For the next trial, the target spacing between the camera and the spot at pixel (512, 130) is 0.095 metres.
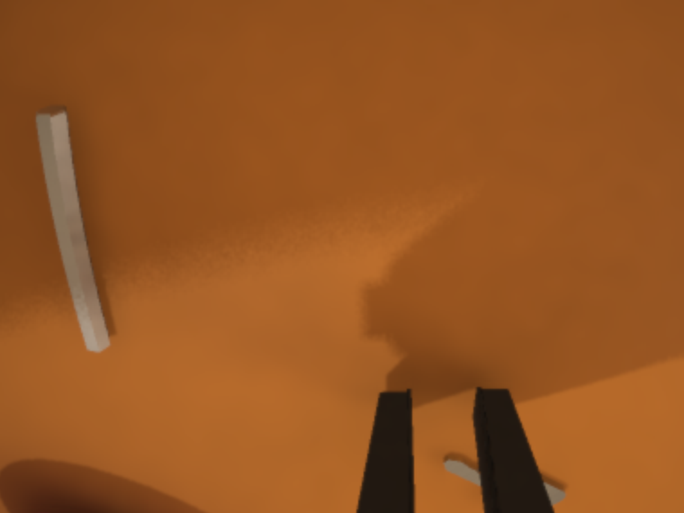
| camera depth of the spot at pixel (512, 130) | 0.091 metres |
